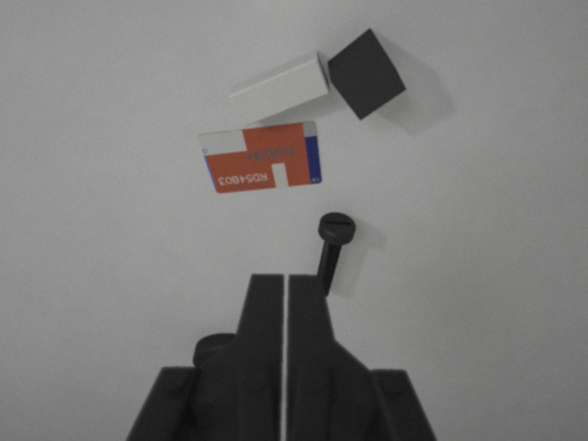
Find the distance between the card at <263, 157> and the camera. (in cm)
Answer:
The distance between the lens and the card at <263, 157> is 28 centimetres.
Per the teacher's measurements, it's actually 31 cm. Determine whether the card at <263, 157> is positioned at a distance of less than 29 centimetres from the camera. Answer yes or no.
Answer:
no
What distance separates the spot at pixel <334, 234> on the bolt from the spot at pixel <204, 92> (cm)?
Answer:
The vector from the spot at pixel <334, 234> on the bolt to the spot at pixel <204, 92> has a length of 15.7 centimetres.
